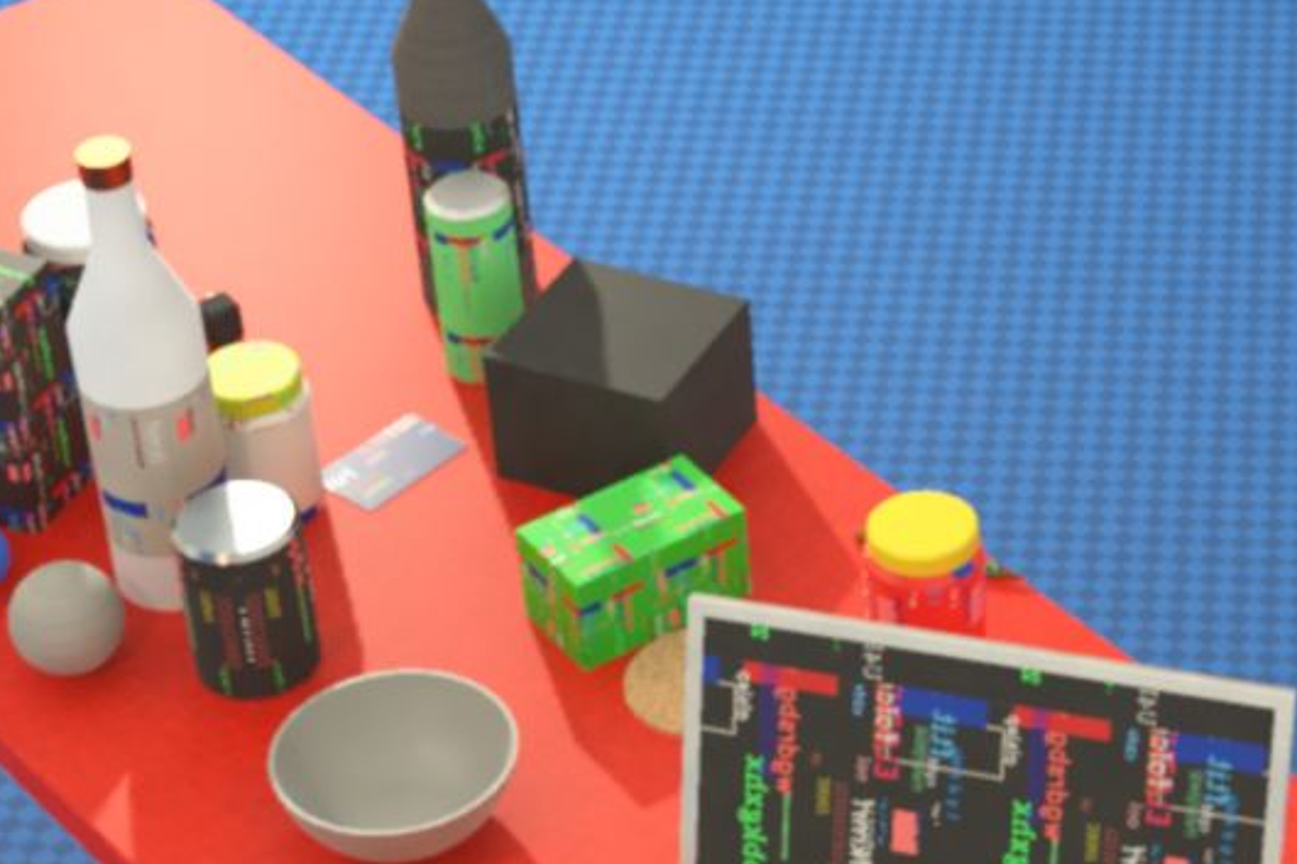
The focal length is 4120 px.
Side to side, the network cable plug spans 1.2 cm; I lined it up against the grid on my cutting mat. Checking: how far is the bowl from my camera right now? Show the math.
Real size ≈ 13.6 cm
Opposite edges: (269, 780), (515, 753)
Size in pixels = √((515 - 269)² + (780 - 753)²) = 247 px
Distance from the camera = focal length × real size / size in pixels = 4120 × 13.6 / 247 = 226.9 cm
